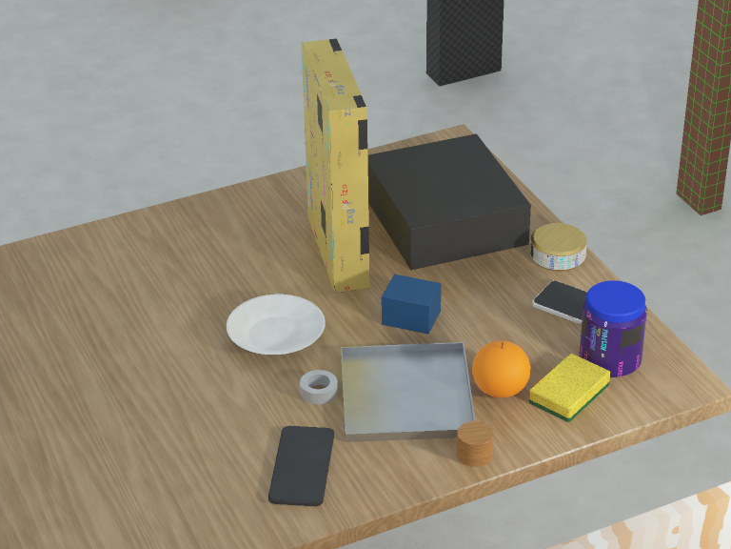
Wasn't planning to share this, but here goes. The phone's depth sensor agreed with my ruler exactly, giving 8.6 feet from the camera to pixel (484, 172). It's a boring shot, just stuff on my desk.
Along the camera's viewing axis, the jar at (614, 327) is 7.5 feet out.
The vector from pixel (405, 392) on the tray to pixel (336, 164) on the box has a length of 1.1 feet.
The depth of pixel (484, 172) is 8.6 feet.
